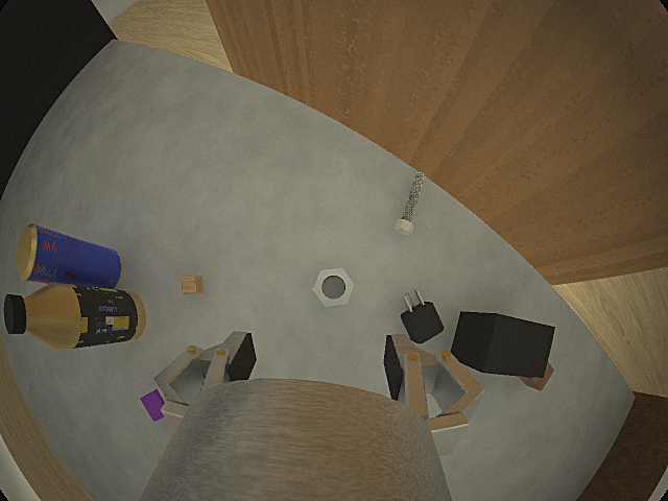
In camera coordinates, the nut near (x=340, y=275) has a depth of 222 millimetres.
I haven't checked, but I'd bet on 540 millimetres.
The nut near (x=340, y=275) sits 222 millimetres from the camera.
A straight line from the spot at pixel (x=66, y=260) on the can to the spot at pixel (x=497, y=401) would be 474 millimetres long.
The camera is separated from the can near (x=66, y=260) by 147 millimetres.
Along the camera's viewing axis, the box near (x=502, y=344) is 164 millimetres out.
